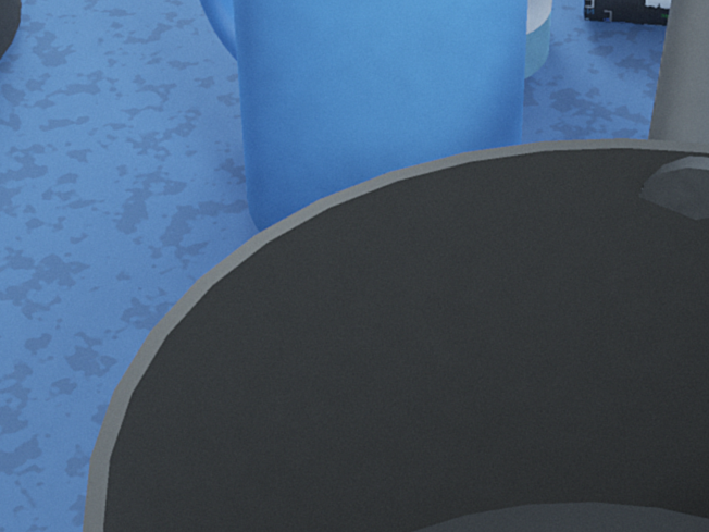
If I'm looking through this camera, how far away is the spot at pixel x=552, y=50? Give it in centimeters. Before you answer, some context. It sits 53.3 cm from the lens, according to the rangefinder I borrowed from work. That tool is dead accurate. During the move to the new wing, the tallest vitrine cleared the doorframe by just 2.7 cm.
53.3 cm

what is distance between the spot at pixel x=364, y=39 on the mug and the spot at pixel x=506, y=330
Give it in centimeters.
8.7 cm

